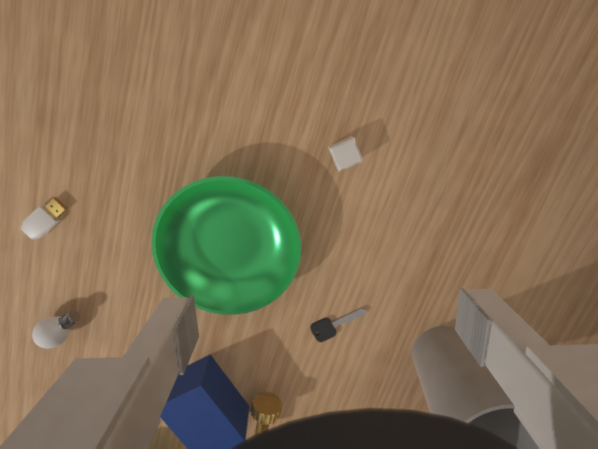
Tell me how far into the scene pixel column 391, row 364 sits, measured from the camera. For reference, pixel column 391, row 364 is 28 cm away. 28 cm
